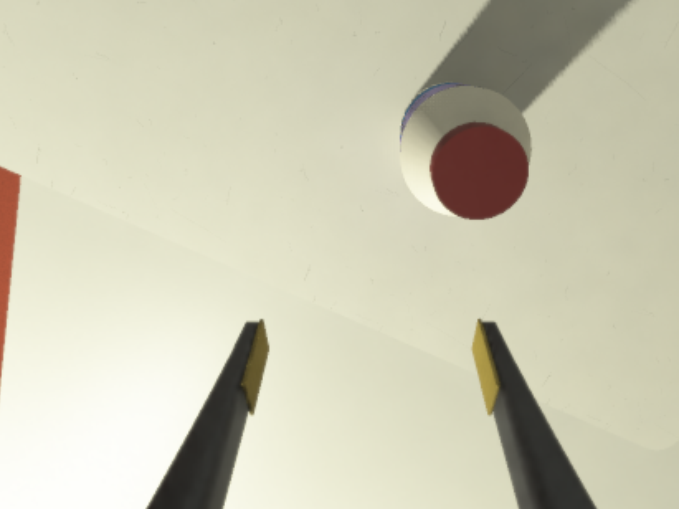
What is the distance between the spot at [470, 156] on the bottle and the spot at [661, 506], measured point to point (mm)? 365
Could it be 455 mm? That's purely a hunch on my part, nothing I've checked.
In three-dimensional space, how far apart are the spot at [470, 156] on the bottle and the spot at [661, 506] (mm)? 365
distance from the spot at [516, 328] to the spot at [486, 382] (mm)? 181
